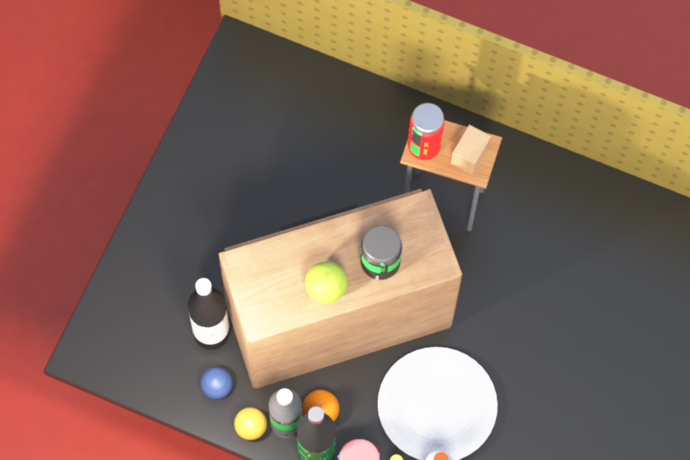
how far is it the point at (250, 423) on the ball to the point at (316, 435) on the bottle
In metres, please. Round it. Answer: 0.2
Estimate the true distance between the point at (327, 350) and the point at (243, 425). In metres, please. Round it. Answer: 0.2
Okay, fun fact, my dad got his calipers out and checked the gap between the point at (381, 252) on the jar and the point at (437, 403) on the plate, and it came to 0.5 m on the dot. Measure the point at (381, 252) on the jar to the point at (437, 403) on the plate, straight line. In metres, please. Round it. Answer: 0.5
